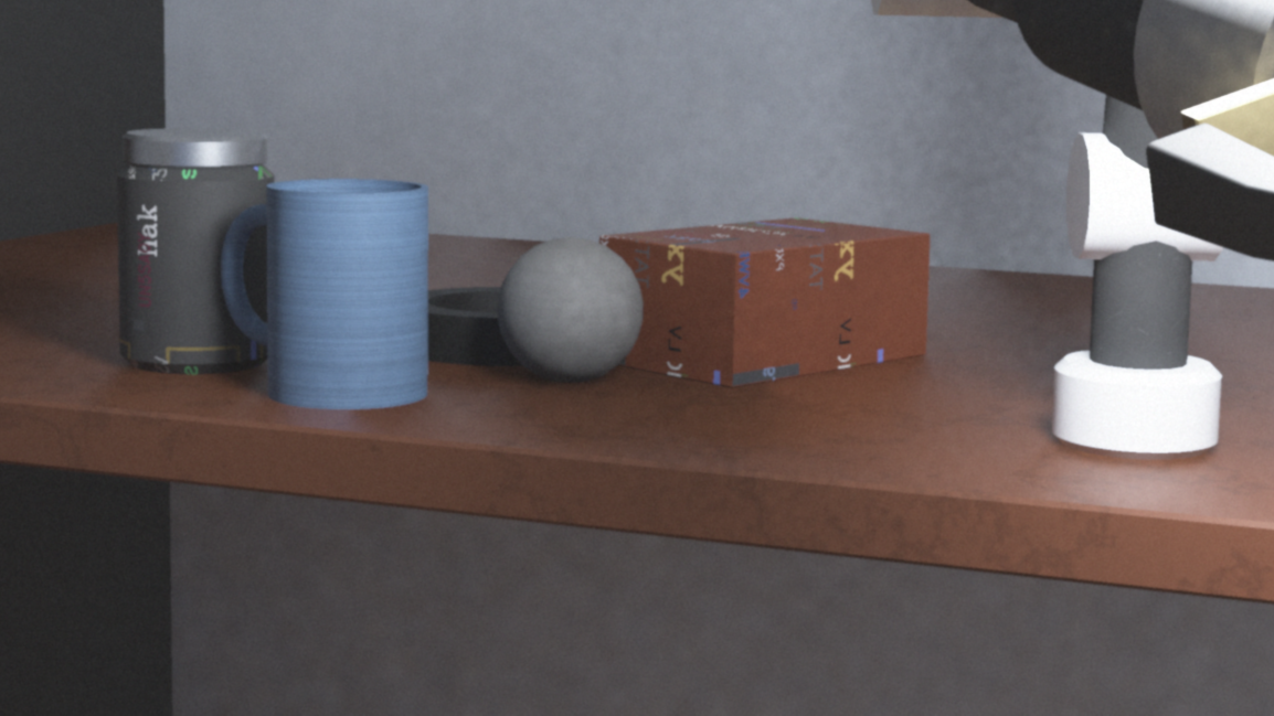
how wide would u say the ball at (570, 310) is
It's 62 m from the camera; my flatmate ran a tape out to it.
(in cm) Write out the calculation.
62 m can't be right, so I'll go by the picture.
Distance ≈ 99.3 cm
Opposite edges: (498, 310), (641, 310)
Apparent size = 641 − 498 = 143 px
Focal length ≈ 2160 px
Actual size = distance × apparent size ÷ focal length = 99.3 × 143 ÷ 2160 = 6.6 cm
